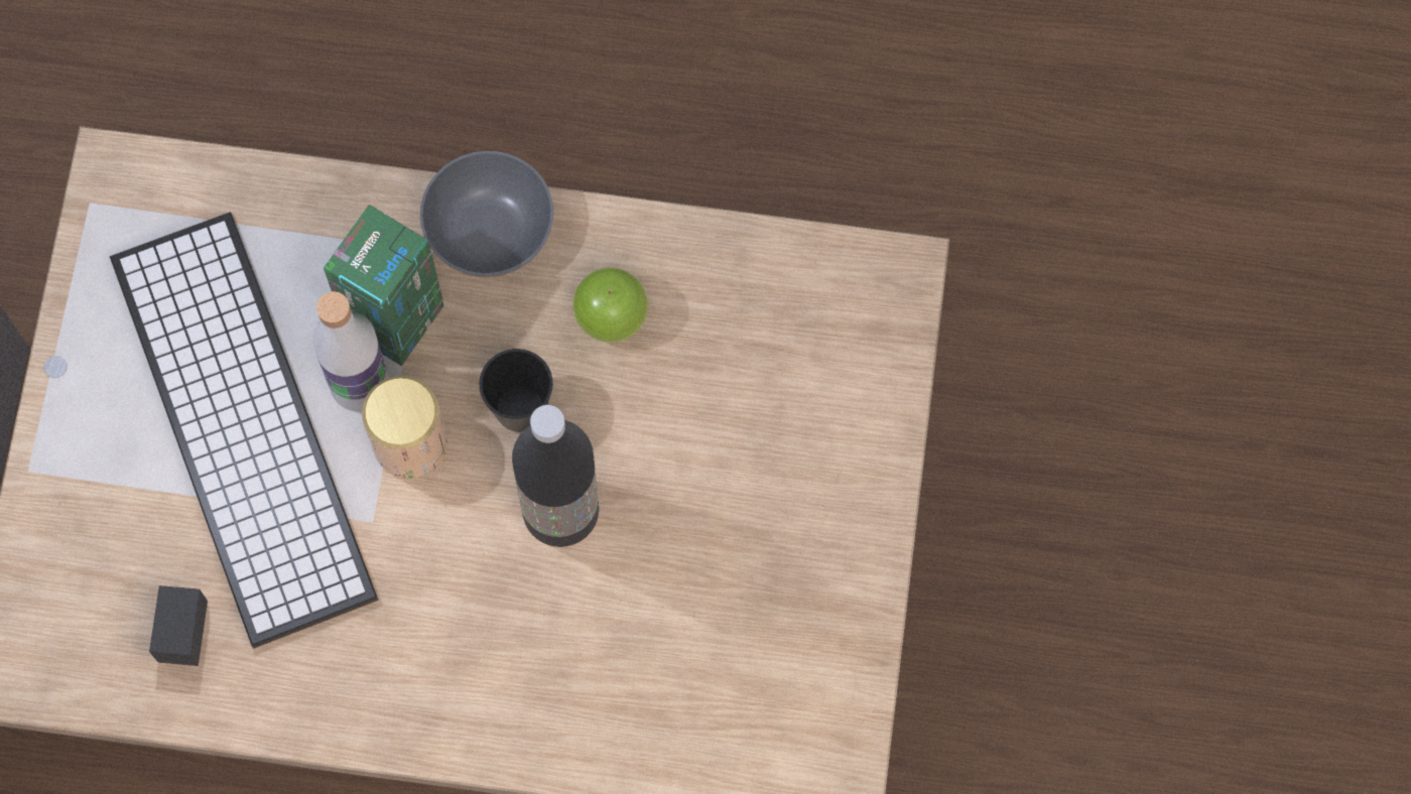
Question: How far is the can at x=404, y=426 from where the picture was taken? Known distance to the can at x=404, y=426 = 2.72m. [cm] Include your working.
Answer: Depth ~ 272.0 cm (as stated)
There's nothing to calculate: the depth is 272.0 cm.
